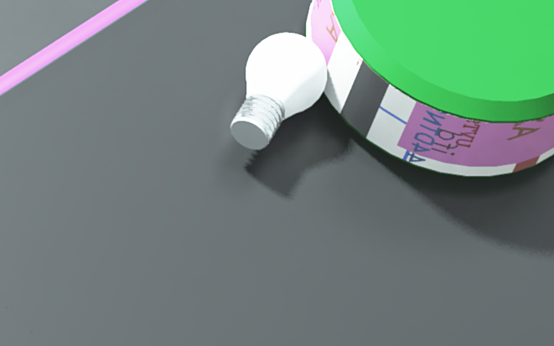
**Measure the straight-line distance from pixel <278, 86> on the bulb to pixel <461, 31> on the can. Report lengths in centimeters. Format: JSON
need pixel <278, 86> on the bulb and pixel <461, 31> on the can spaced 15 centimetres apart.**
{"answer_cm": 5.4}

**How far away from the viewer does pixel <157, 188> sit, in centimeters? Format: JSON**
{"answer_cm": 90.8}

